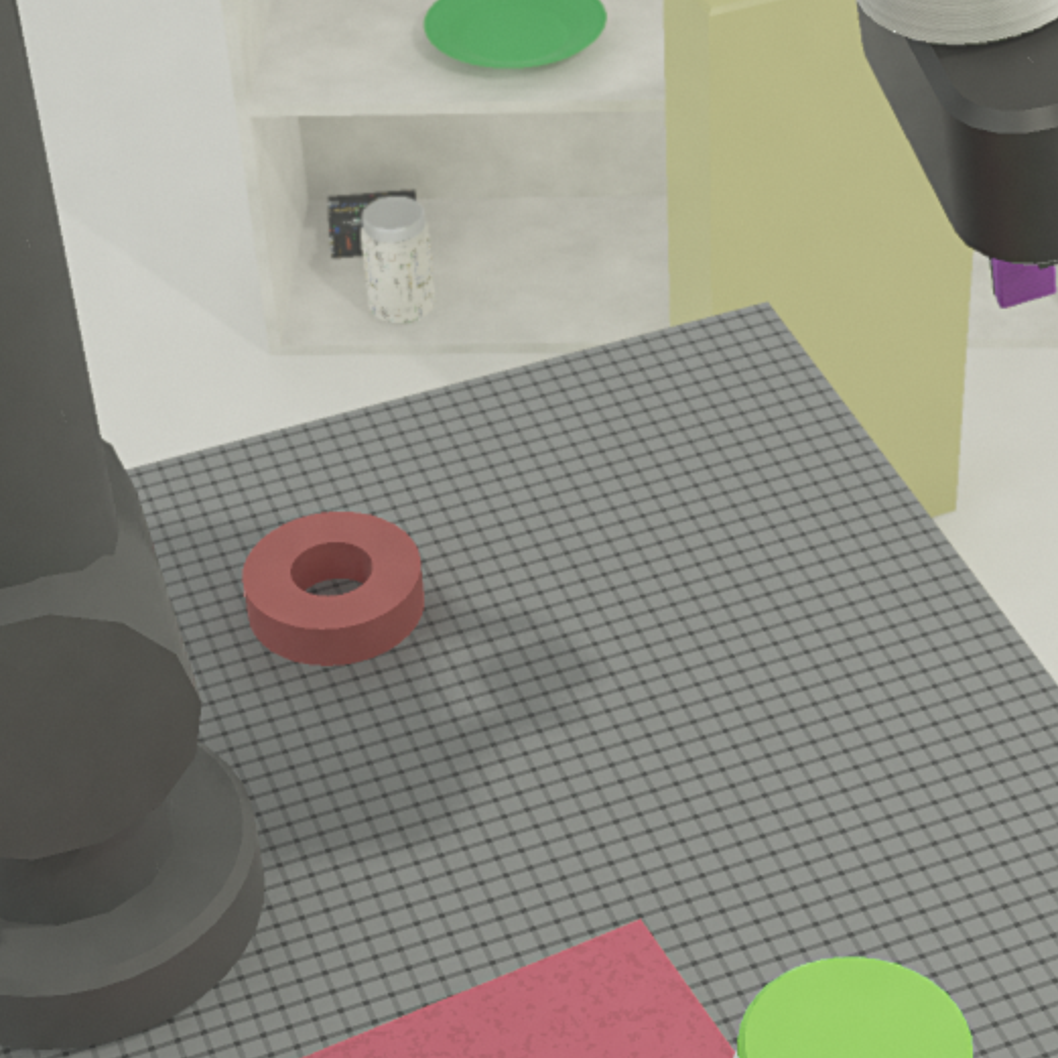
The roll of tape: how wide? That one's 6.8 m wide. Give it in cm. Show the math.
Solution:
6.8 m can't be right, so I'll go by the picture.
Depth ≈ 108.2 cm
Edge pixels: (246, 603), (420, 574)
Size in pixels = sqrt((420 - 246)^2 + (603 - 574)^2) = 176 px
Focal length ≈ 2820 px
Actual size = depth * size in pixels / focal length = 108.2 * 176 / 2820 = 6.8 cm
